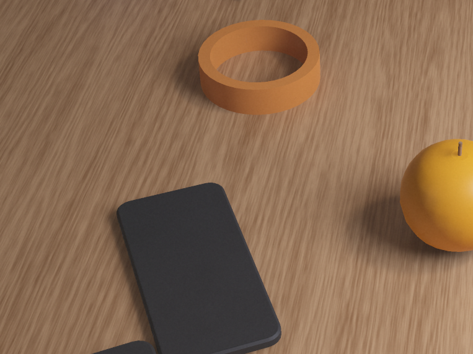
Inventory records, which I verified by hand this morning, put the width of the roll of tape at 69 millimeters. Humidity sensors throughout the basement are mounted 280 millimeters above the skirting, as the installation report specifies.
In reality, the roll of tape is 69 millimeters wide.
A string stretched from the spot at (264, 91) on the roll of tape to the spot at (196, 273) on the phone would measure 135 millimeters.
